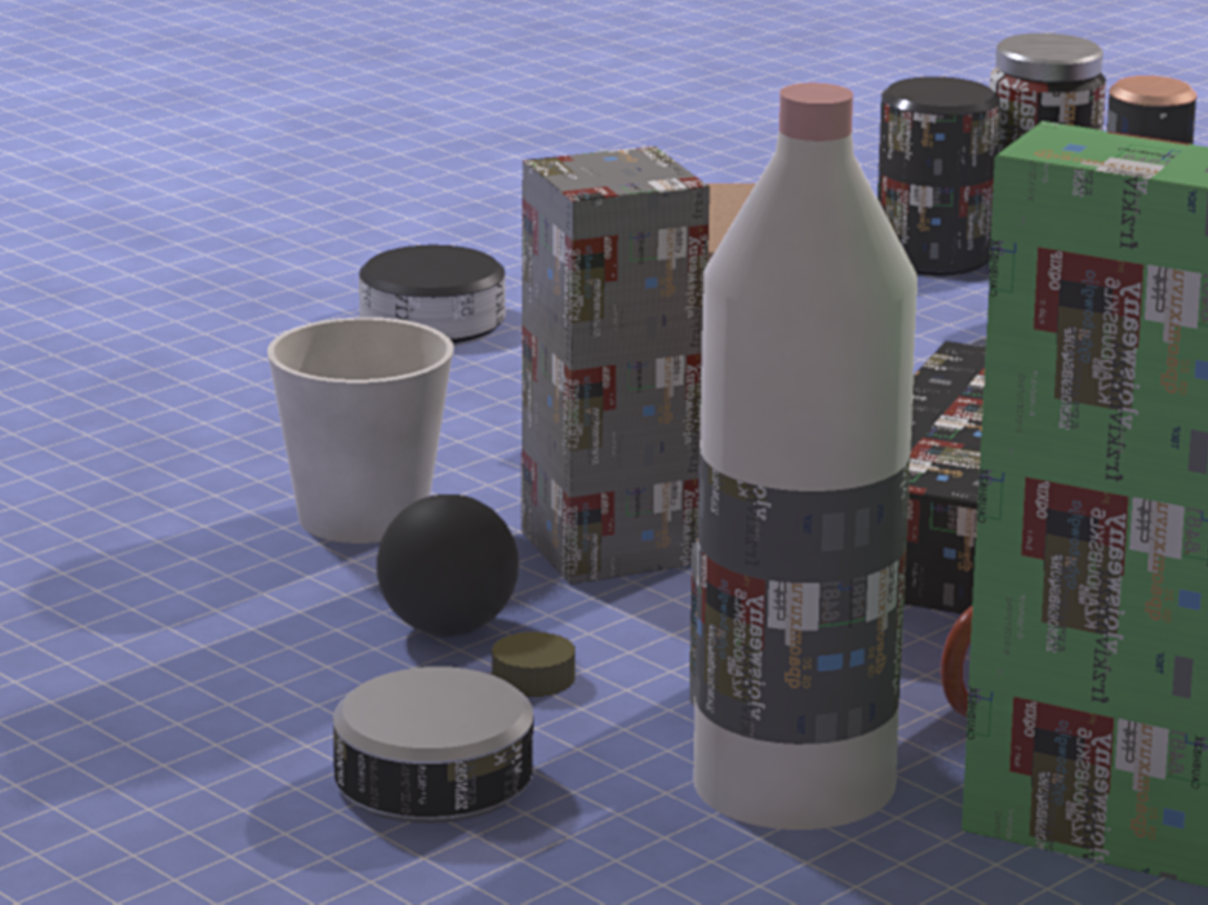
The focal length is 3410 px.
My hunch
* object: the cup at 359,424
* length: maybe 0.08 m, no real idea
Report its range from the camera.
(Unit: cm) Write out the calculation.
Actual size ~ 12.0 cm
Endpoints: (360, 317), (360, 542)
Size in pixels = 542 - 317 = 225 px
Depth = focal length * actual size / size in pixels = 3410 * 12.0 / 225 = 181.9 cm
